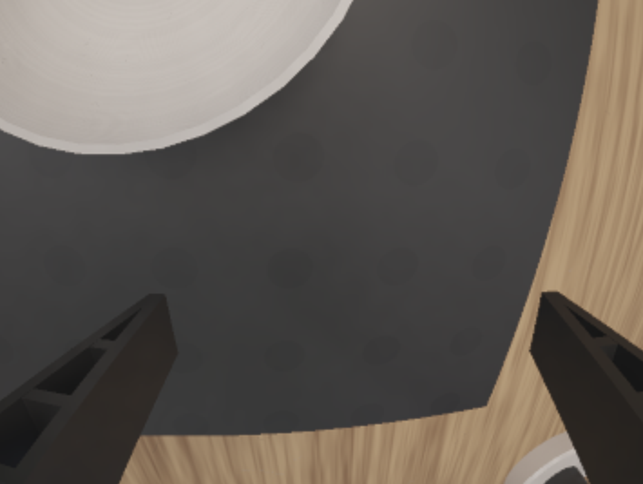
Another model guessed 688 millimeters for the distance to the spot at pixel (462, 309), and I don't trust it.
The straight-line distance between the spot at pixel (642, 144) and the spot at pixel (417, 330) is 170 millimeters.
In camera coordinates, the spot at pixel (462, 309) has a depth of 239 millimeters.
